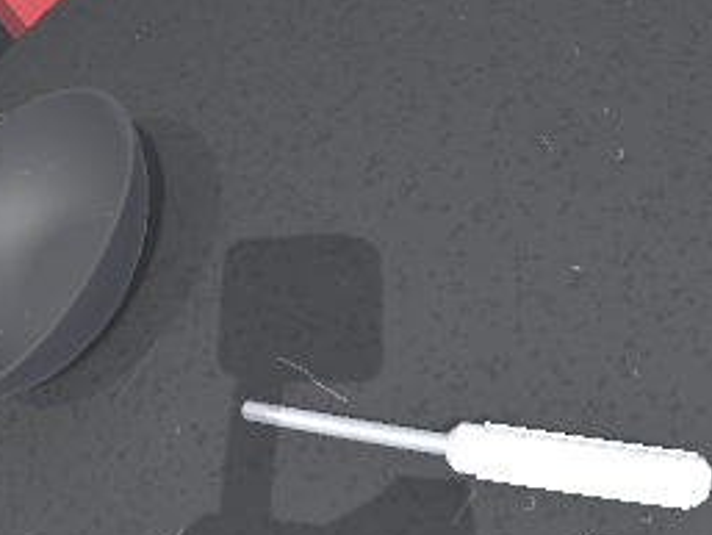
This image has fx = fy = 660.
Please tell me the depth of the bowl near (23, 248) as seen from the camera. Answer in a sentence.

The depth of the bowl near (23, 248) is 11.9 in.

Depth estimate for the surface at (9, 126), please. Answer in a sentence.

Measured from the camera, the surface at (9, 126) is 11.3 in away.

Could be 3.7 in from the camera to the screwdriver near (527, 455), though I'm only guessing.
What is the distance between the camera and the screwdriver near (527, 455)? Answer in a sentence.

Relative to the camera, the screwdriver near (527, 455) sits at a depth of 7 in.

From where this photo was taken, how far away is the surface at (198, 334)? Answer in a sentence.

In camera coordinates, the surface at (198, 334) has a depth of 9.9 in.

